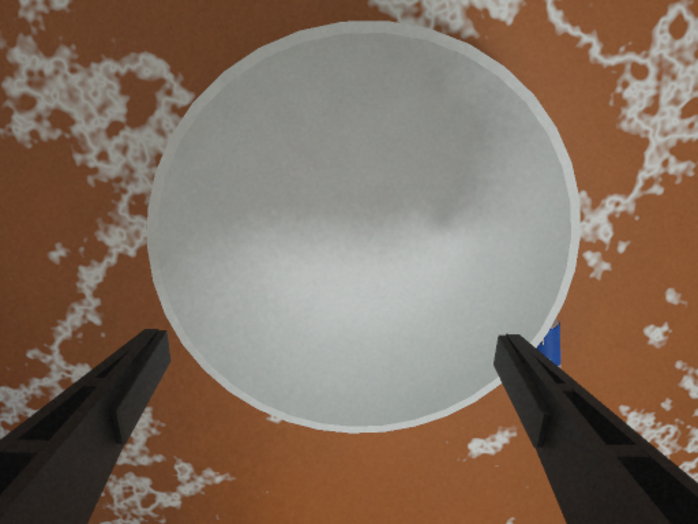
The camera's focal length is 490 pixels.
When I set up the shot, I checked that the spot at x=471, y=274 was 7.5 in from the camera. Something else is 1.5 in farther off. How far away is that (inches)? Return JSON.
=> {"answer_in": 9}
